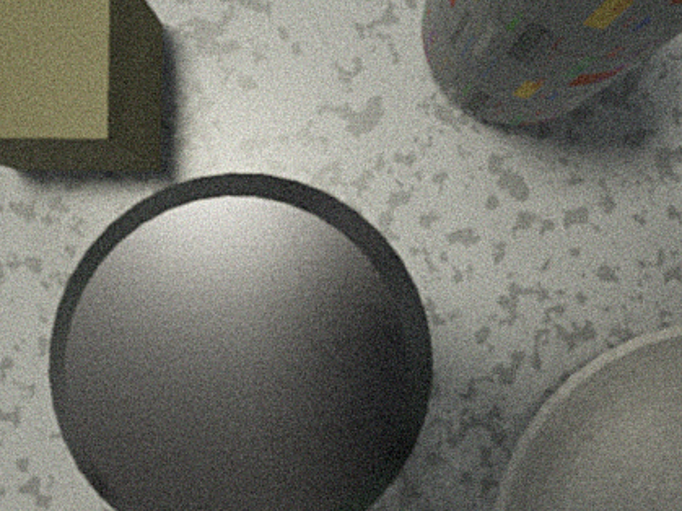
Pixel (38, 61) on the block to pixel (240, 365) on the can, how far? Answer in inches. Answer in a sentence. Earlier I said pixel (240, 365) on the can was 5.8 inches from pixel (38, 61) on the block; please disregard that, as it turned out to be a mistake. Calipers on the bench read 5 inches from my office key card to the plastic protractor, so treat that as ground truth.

The vector from pixel (38, 61) on the block to pixel (240, 365) on the can has a length of 5 inches.

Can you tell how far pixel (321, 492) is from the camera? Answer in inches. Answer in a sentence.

Seen from the camera, pixel (321, 492) lies at a depth of 3.2 inches.

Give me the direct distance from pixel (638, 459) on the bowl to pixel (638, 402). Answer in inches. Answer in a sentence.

Going straight from pixel (638, 459) on the bowl to pixel (638, 402) covers 0.8 inches.

